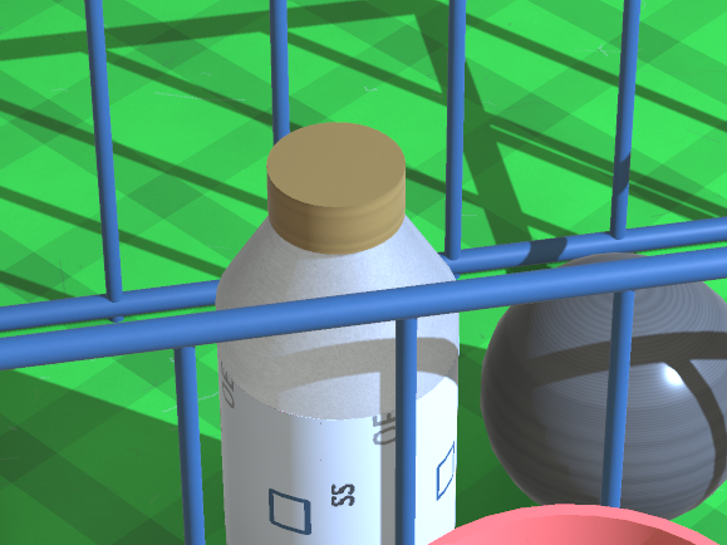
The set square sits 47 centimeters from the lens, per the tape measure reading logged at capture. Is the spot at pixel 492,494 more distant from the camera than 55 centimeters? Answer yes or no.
yes
